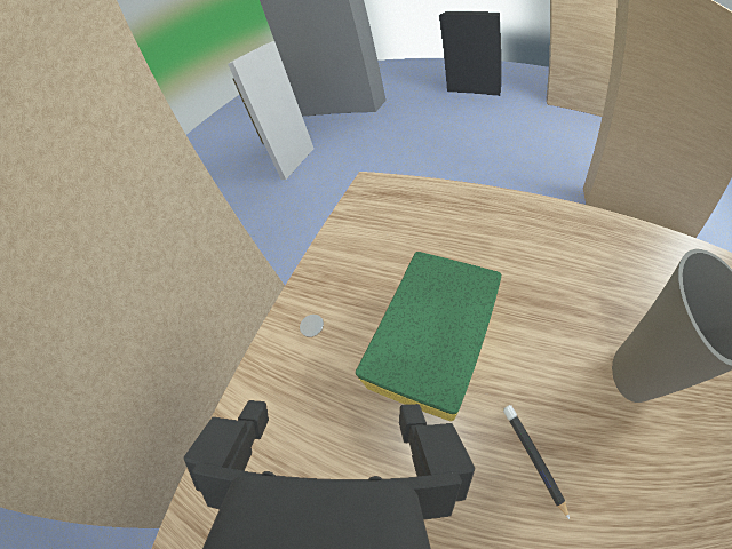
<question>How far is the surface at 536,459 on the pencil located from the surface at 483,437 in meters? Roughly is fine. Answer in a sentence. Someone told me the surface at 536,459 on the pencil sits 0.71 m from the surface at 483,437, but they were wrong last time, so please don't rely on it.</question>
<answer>A straight line from the surface at 536,459 on the pencil to the surface at 483,437 would be 0.04 m long.</answer>
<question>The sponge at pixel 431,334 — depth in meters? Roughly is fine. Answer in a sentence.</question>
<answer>The sponge at pixel 431,334 sits 0.19 m from the camera.</answer>
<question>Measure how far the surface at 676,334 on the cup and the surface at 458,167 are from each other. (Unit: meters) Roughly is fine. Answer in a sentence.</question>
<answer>A straight line from the surface at 676,334 on the cup to the surface at 458,167 would be 1.89 m long.</answer>
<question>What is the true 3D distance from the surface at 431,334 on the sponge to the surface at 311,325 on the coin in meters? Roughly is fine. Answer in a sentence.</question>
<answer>Measured in 3D, the distance from the surface at 431,334 on the sponge to the surface at 311,325 on the coin is 0.11 m.</answer>
